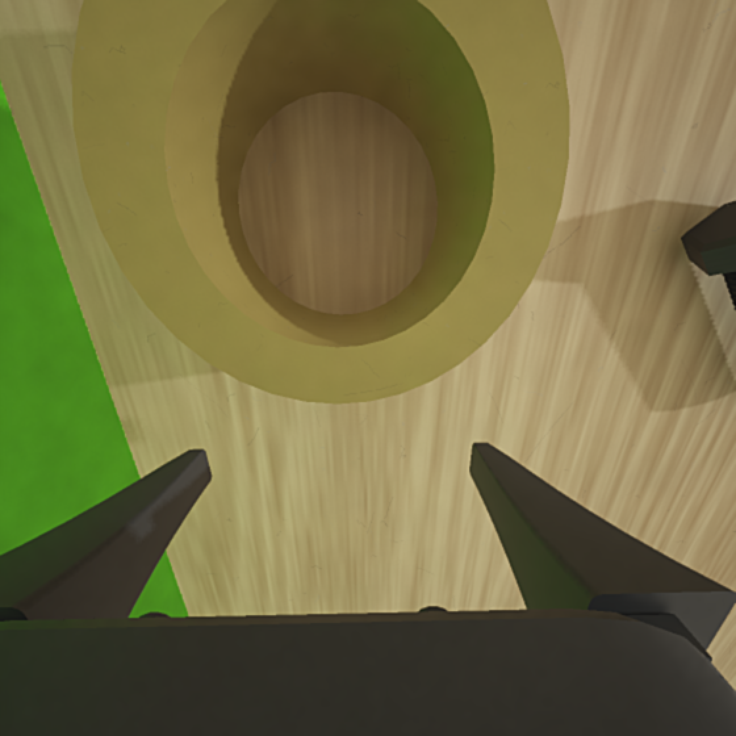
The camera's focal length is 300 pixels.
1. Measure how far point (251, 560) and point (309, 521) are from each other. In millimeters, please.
About 46 millimeters
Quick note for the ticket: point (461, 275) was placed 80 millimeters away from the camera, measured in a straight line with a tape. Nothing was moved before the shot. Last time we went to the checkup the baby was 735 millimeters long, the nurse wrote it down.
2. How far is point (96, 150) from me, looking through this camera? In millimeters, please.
About 64 millimeters
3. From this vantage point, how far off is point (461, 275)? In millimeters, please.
80 millimeters
